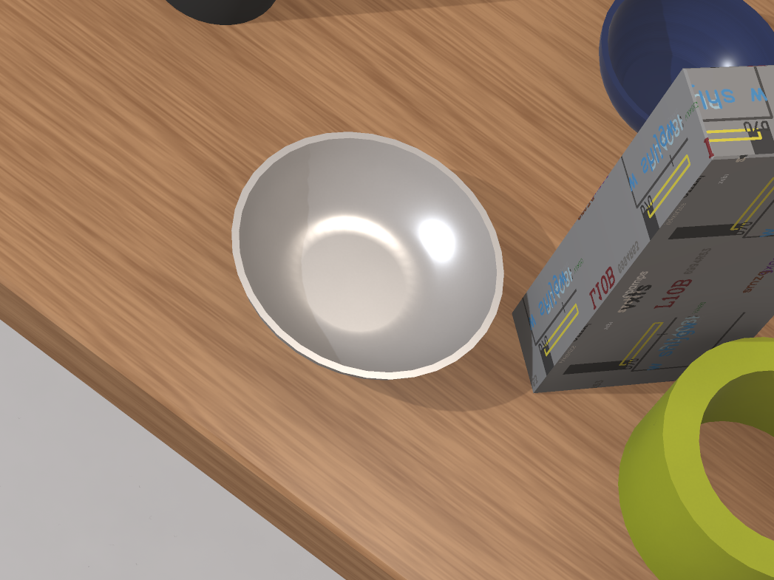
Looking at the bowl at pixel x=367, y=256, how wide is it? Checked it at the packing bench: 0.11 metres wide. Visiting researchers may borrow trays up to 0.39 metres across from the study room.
Using the given value, 0.11 metres.
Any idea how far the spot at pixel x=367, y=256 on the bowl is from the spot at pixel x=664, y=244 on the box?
Straight line: 0.15 metres.
